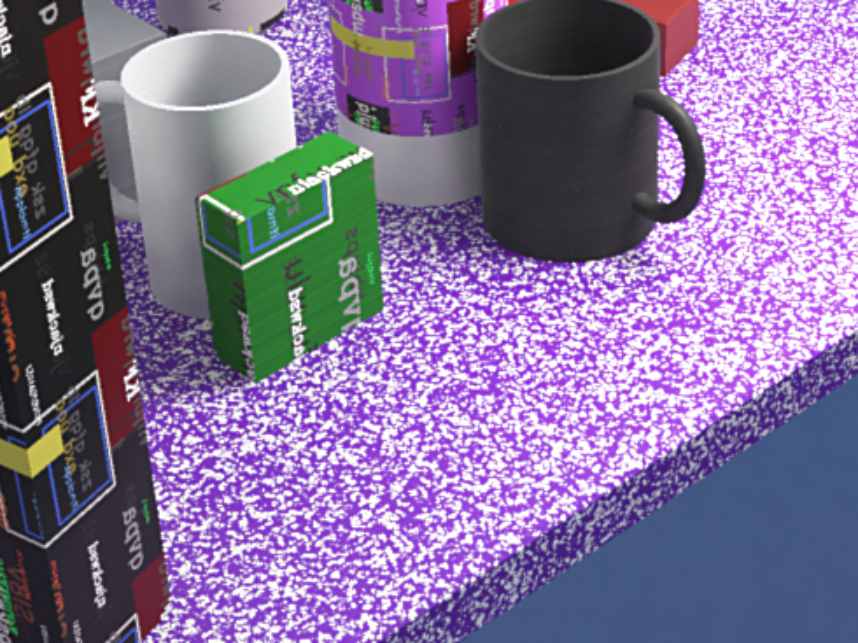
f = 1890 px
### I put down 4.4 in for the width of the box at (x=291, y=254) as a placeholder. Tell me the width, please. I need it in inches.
3.2

